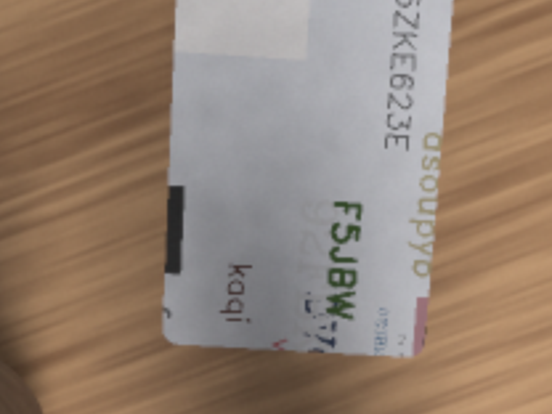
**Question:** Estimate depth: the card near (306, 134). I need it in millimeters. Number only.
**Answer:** 223

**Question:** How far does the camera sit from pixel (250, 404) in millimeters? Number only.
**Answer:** 231

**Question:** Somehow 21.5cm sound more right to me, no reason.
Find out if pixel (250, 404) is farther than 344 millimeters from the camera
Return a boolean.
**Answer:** false

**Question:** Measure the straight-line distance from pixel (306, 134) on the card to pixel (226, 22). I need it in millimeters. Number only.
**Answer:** 27

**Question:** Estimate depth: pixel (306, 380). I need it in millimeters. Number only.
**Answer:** 230

